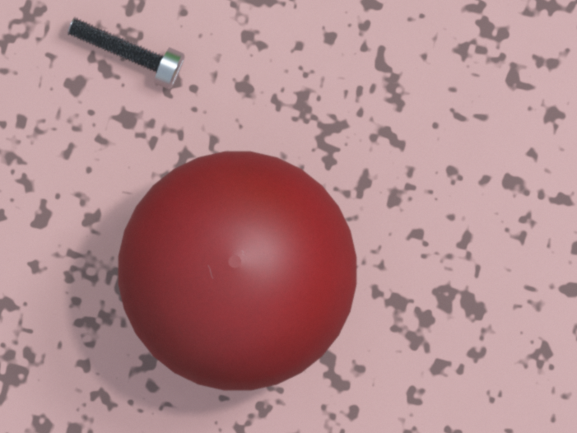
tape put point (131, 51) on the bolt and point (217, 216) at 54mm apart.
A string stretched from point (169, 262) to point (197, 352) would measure 18mm.
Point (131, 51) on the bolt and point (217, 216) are 54mm apart.
